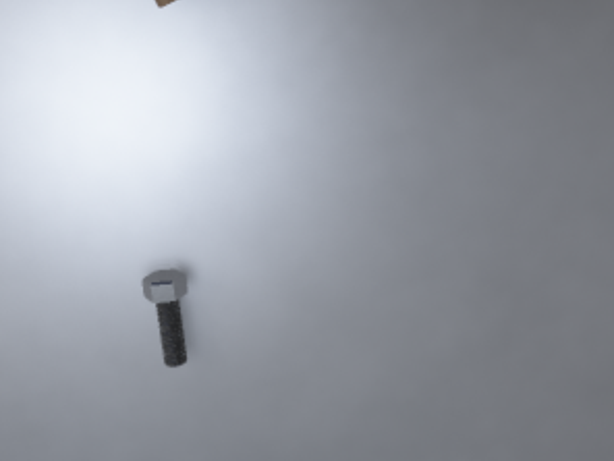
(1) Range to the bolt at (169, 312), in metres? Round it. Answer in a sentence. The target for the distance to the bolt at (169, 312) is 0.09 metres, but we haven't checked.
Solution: Measured from the camera, the bolt at (169, 312) is 0.46 metres away.
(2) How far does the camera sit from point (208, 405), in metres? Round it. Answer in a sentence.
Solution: The distance from the camera to point (208, 405) is 0.49 metres.
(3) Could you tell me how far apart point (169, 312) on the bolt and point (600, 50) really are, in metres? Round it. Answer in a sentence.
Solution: The distance from point (169, 312) on the bolt to point (600, 50) is 0.26 metres.
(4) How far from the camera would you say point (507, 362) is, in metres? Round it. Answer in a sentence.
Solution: The depth at point (507, 362) is 0.49 metres.
